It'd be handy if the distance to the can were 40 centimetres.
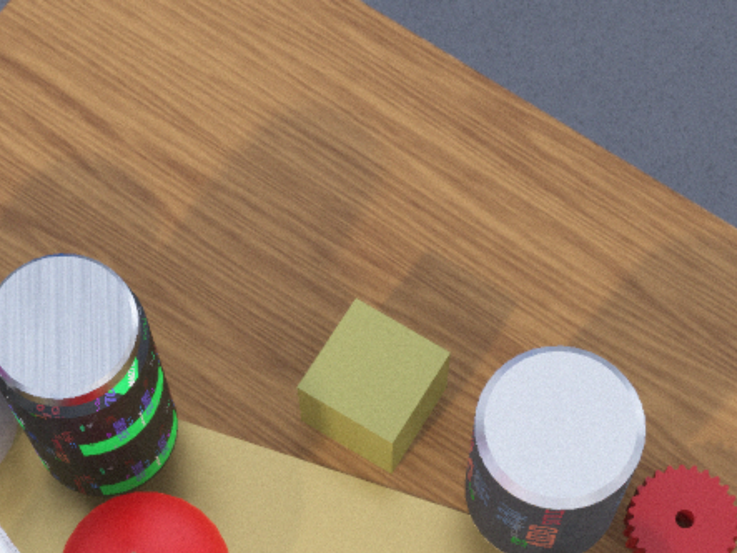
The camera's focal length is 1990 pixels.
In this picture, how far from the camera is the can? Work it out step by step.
True size ≈ 7.1 cm
Edge pixels: (475, 420), (626, 488)
Apparent size = sqrt((626 - 475)^2 + (488 - 420)^2) = 166 px
Depth = focal length * true size / apparent size = 1990 * 7.1 / 166 = 85.1 cm
